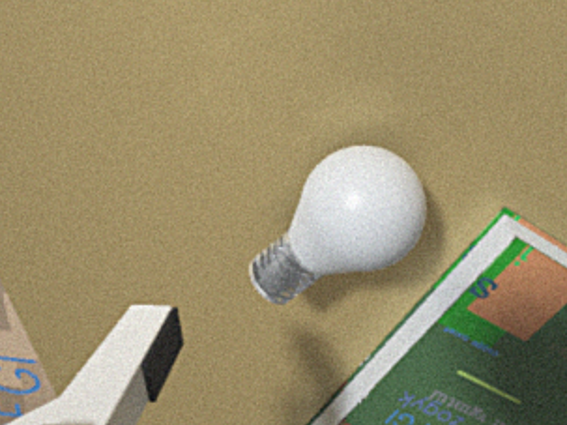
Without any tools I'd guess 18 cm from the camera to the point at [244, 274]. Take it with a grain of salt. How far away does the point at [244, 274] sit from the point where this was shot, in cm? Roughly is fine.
19
